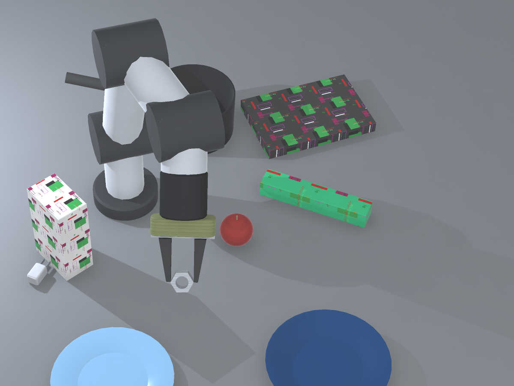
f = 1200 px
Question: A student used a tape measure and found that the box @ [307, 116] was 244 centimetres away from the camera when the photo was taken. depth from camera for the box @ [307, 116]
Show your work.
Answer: Depth = 244.0 cm, as given
No estimate is needed, so the answer is 244.0 cm.
